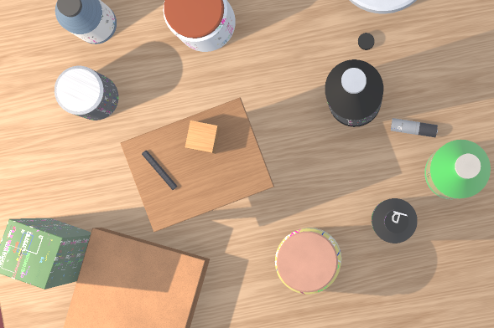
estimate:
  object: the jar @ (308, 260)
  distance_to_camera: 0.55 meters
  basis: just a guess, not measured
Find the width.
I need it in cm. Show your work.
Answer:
Depth ~ 179.5 cm
Opposite edges: (275, 261), (340, 261)
Size in the image = 340 - 275 = 65 px
Focal length ~ 1340 px
Physical size = depth * size in the image / focal length = 179.5 * 65 / 1340 = 8.7 cm
